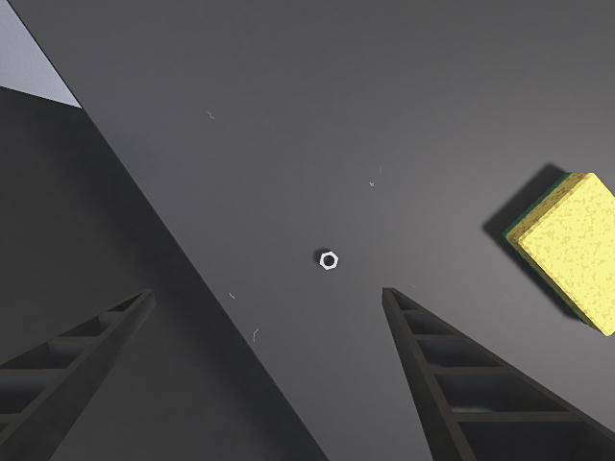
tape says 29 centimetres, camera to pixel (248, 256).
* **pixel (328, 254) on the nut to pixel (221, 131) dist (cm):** 12
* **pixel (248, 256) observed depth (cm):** 29
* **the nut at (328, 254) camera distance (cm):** 28
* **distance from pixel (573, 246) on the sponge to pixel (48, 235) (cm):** 62
